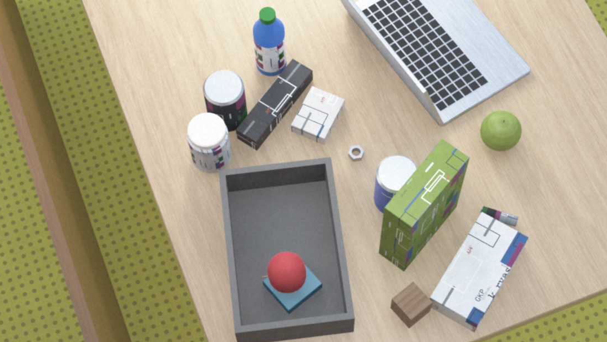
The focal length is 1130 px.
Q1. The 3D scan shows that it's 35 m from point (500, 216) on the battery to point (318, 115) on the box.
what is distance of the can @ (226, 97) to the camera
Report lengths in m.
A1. 2.01 m.

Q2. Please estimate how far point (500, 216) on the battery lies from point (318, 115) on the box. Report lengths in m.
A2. About 0.38 m, going by the photo. Is 35 m a typo?

